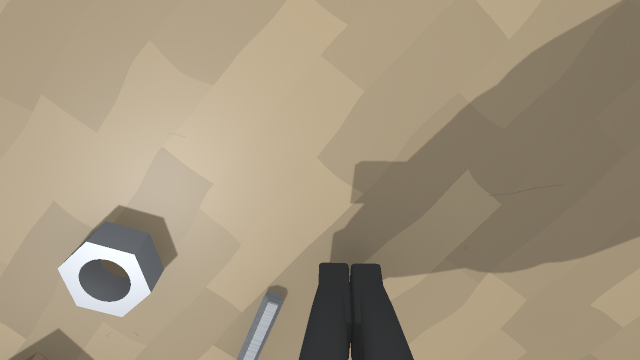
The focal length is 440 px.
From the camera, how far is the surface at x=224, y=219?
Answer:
about 5.8 inches
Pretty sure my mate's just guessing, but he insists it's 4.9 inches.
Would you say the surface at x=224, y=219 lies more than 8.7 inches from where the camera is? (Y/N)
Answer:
N
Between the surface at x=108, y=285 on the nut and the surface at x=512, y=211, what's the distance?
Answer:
about 5.5 inches
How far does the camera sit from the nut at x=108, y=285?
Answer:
about 5.9 inches
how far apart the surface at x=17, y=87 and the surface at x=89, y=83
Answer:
about 0.8 inches
